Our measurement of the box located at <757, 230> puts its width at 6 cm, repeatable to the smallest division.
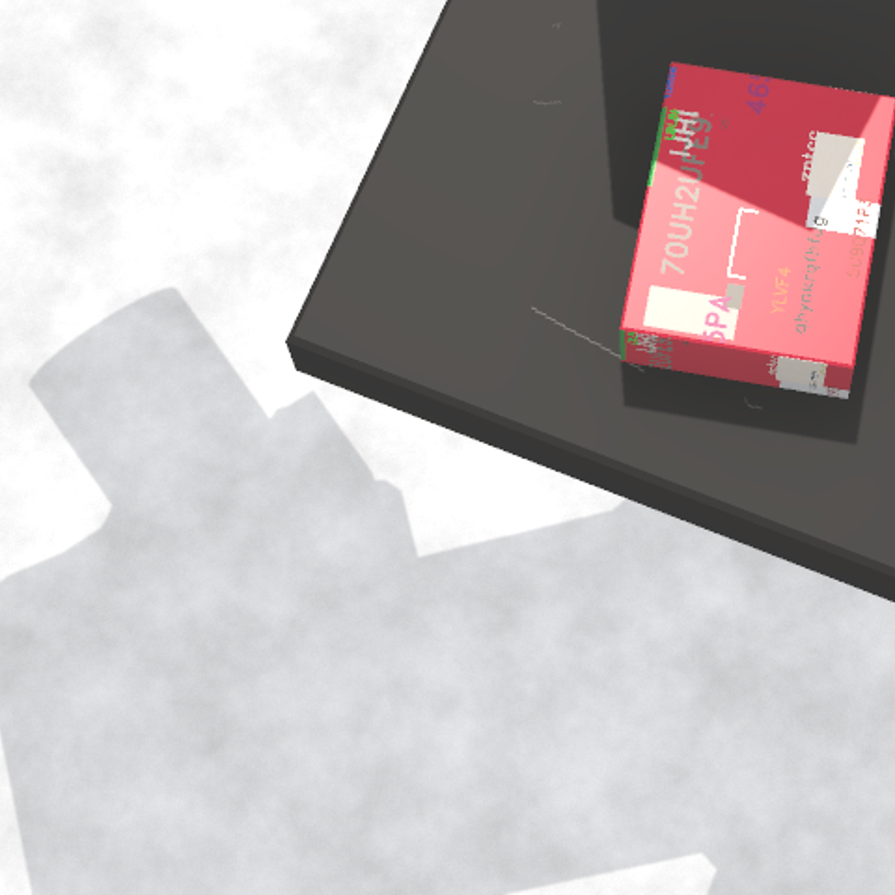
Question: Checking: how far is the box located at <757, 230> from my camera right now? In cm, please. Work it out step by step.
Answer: Physical size = 6.0 cm, as given
Edges: (643, 210), (871, 248)
Size in the image = √((871 − 643)² + (248 − 210)²) = 231 px
Focal length ≈ 2800 px
Depth = focal length × physical size ÷ size in the image = 2800 × 6.0 ÷ 231 = 72.7 cm
